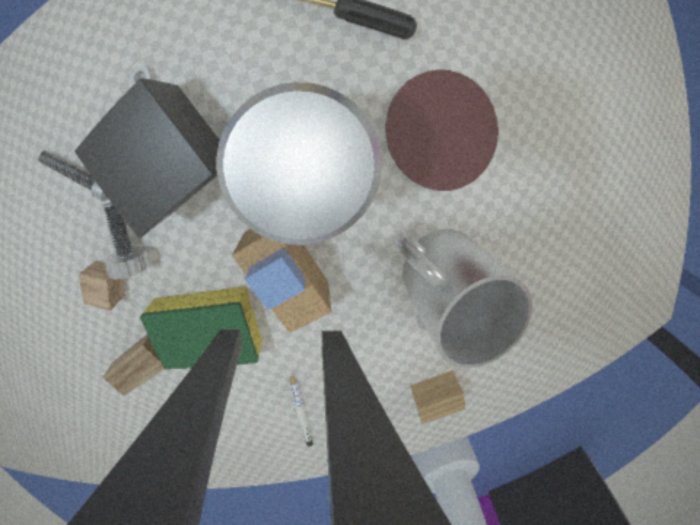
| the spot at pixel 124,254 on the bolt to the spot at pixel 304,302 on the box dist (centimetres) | 14.8 |
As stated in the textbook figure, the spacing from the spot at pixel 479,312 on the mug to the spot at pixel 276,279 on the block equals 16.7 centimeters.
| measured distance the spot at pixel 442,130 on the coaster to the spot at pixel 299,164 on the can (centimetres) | 15.8 |
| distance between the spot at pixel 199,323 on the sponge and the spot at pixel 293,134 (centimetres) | 18.9 |
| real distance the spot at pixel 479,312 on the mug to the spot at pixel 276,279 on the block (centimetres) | 16.7 |
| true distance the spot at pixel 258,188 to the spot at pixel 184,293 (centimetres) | 19.2 |
